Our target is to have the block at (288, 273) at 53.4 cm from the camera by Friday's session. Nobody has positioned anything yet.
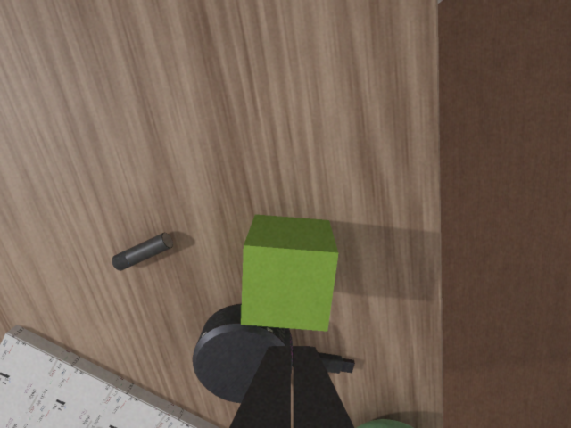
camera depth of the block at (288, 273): 20.8 cm
